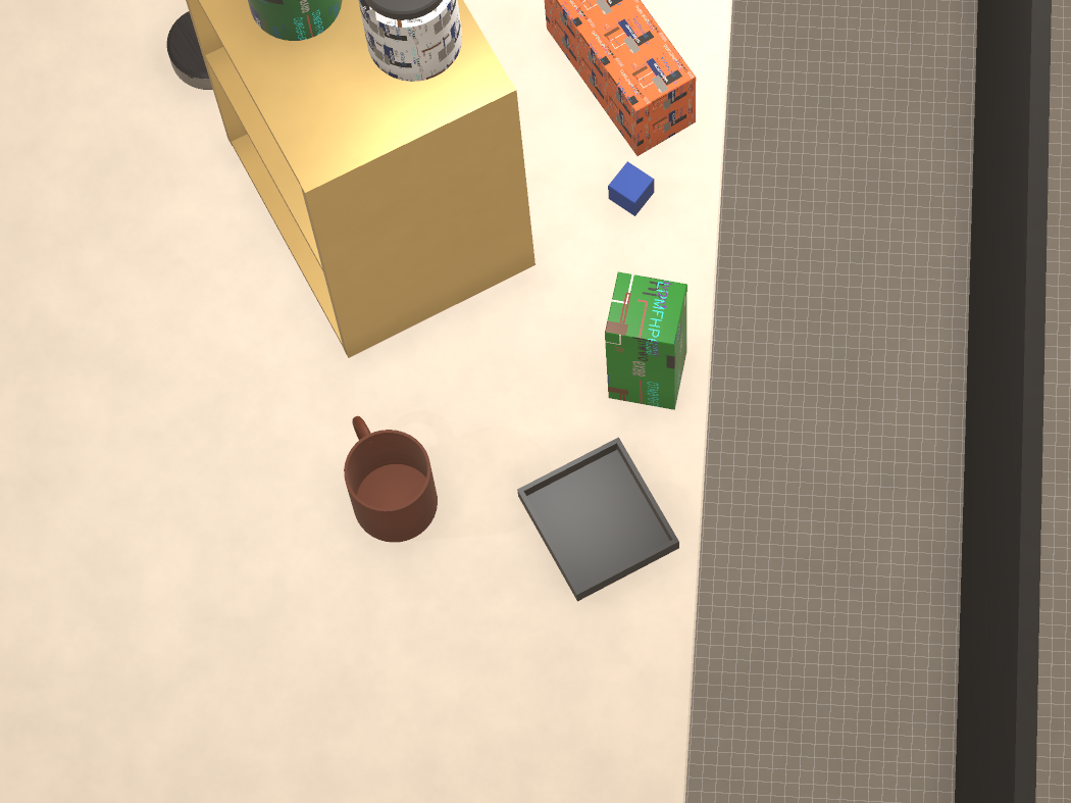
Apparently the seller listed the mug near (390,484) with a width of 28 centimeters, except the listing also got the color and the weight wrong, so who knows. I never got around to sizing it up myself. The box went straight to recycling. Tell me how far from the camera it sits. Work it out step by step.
Actual size ~ 8.6 cm
Opposite edges: (347, 486), (431, 467)
Size in the image = sqrt((431 - 347)**2 + (486 - 467)**2) = 86 px
Focal length ~ 3240 px
Depth = focal length * actual size / size in the image = 3240 * 8.6 / 86 = 324.0 cm
